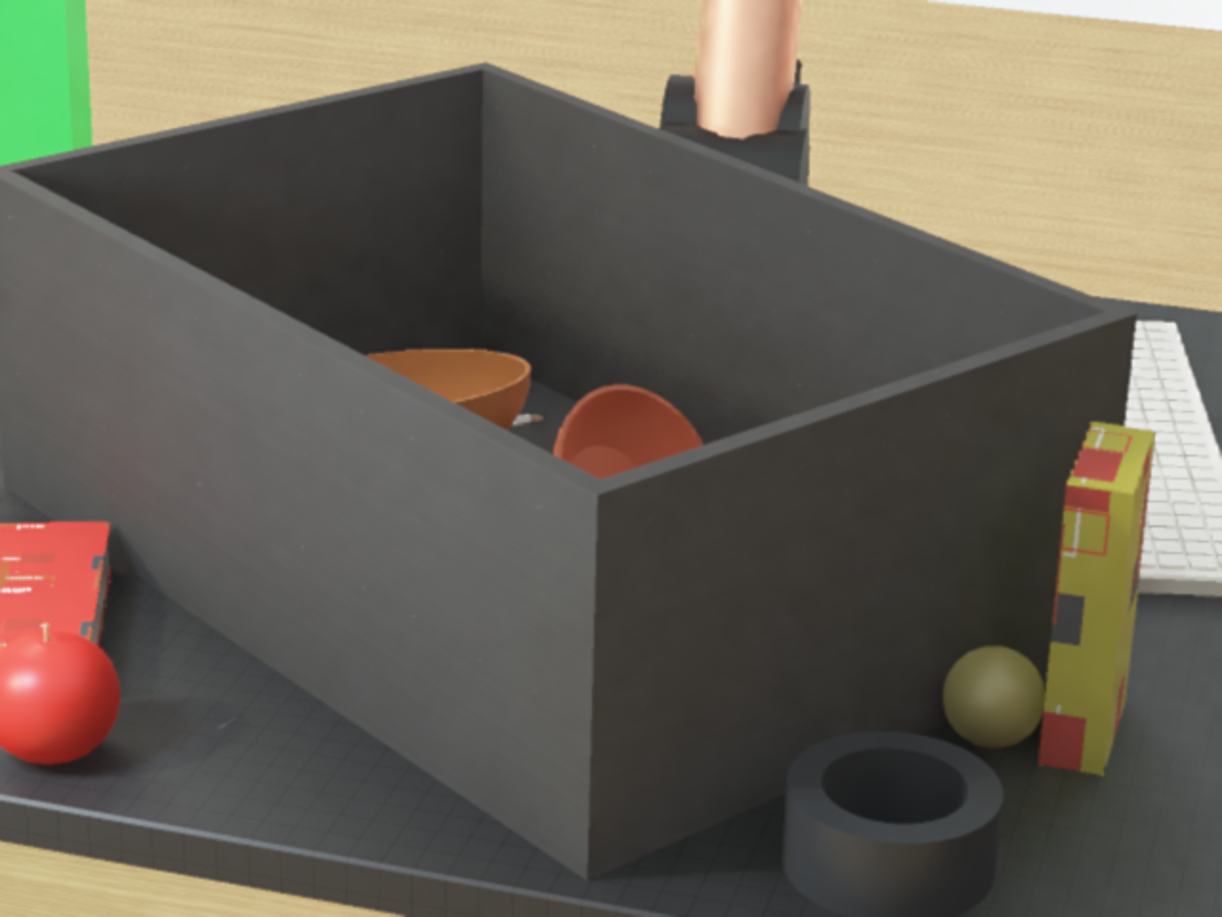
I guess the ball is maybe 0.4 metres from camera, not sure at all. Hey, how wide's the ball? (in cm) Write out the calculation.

Distance from the camera: about 160.1 cm
Endpoints: (944, 697), (1043, 697)
Apparent size = 1043 - 944 = 99 px
Focal length: about 2880 px
Actual size = distance from the camera * apparent size / focal length = 160.1 * 99 / 2880 = 5.5 cm
